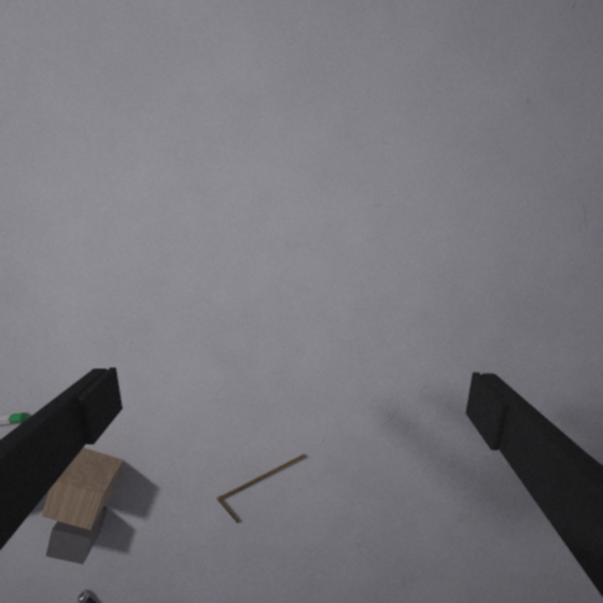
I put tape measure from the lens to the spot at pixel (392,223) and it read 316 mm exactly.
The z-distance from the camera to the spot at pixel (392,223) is 316 mm.
